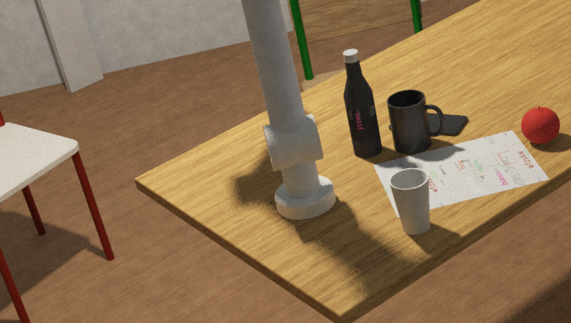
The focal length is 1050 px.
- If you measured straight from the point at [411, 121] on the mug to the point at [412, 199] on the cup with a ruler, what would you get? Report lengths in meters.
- approximately 0.3 m
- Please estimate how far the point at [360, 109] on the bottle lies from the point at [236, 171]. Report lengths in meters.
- approximately 0.31 m
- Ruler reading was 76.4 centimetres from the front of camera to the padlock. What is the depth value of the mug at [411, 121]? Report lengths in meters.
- approximately 2.13 m
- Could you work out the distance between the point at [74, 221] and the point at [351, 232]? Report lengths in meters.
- approximately 2.13 m
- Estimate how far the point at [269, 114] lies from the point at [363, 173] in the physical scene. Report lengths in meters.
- approximately 0.28 m
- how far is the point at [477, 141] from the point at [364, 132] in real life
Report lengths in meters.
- approximately 0.23 m
